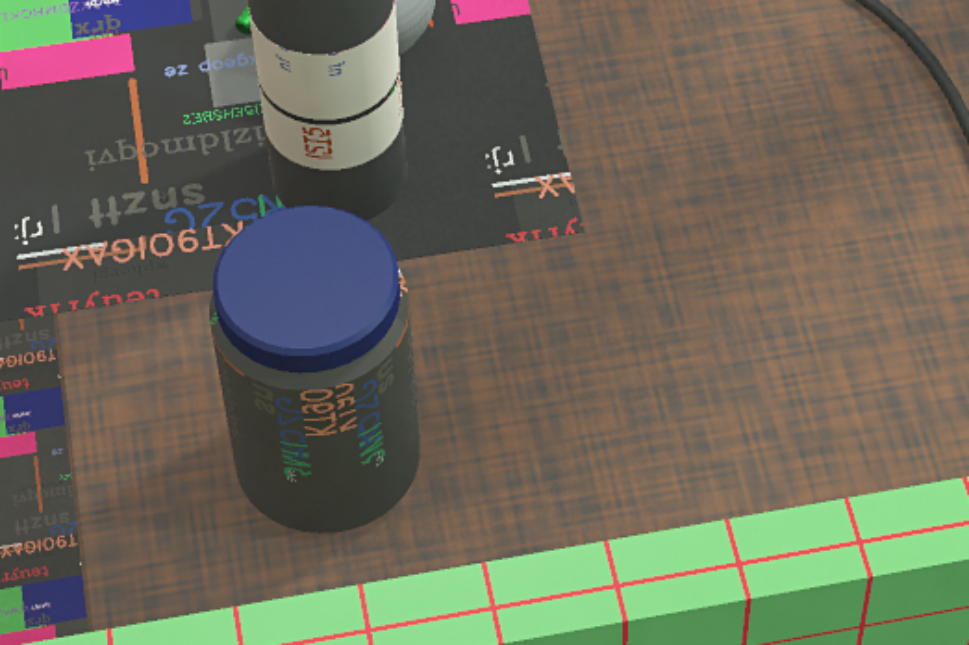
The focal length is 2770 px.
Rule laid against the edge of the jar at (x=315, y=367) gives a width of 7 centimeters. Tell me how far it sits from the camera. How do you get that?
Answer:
True size = 7.0 cm (from the question)
Endpoints: (219, 377), (412, 362)
Size in the image = √((412 − 219)² + (377 − 362)²) = 194 px
Distance = focal length × true size ÷ size in the image = 2770 × 7.0 ÷ 194 = 99.9 cm
